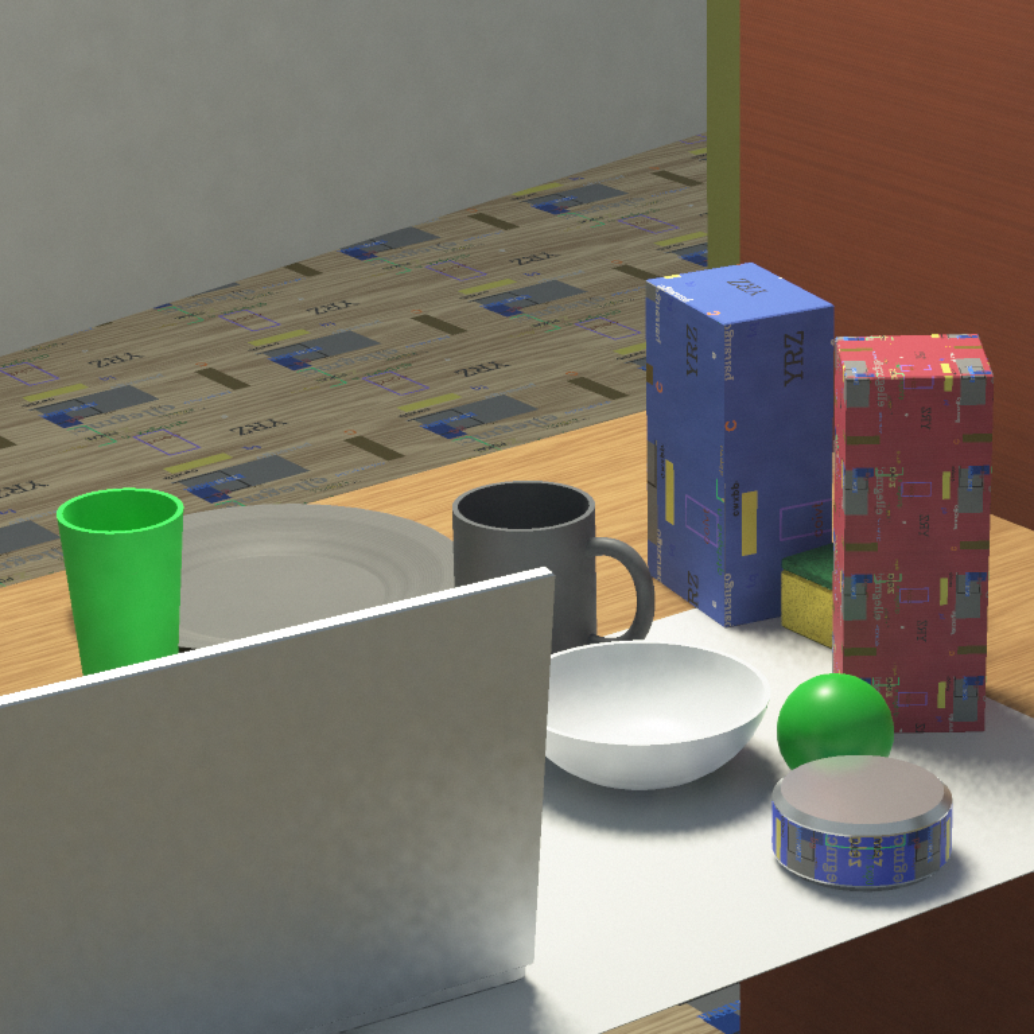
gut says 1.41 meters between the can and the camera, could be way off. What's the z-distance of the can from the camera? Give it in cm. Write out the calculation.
Actual size ≈ 8.4 cm
Edges: (772, 823), (951, 823)
Size in the image = 951 − 772 = 179 px
Focal length ≈ 3690 px
Distance from the camera = focal length × actual size / size in the image = 3690 × 8.4 / 179 = 173.2 cm
